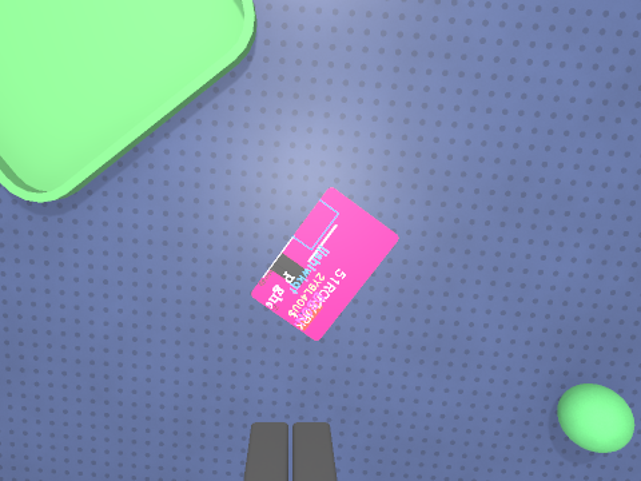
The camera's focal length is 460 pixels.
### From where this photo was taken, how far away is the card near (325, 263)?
approx. 286 mm

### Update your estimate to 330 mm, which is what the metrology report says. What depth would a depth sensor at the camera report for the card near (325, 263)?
330 mm

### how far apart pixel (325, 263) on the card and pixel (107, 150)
approx. 167 mm

